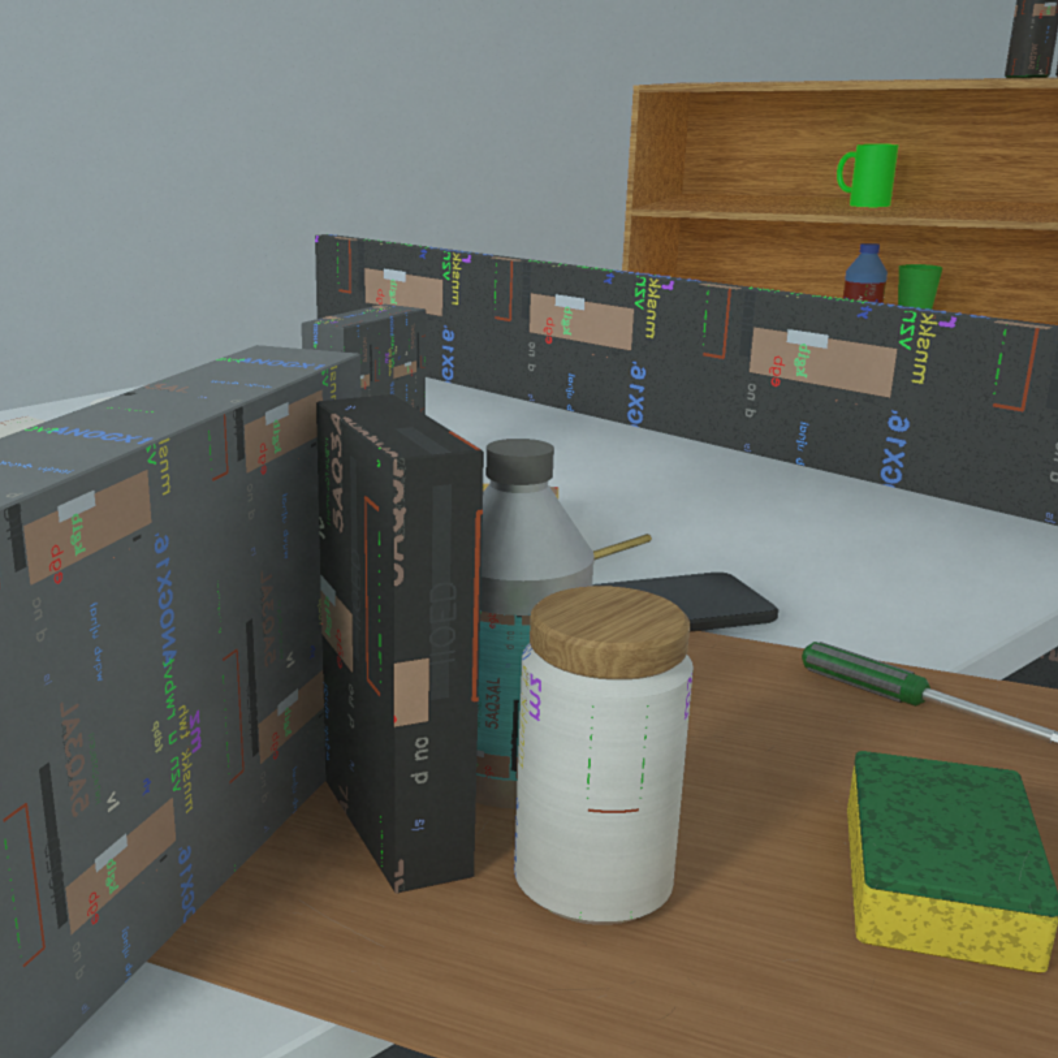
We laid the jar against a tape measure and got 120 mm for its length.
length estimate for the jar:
120 mm
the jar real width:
57 mm
